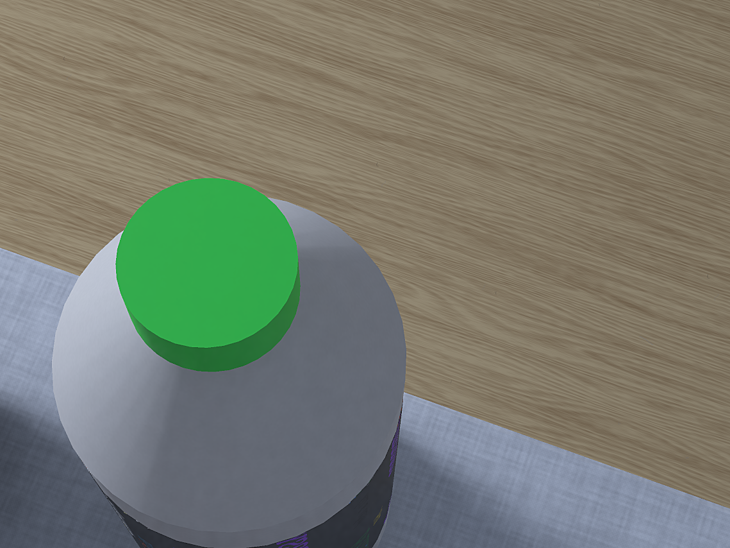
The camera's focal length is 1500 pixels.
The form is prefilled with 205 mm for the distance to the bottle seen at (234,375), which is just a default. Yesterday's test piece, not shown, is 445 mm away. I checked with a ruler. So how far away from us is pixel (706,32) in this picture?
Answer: 1396 mm
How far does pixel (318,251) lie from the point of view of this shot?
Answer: 283 mm
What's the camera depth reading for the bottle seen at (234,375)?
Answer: 260 mm
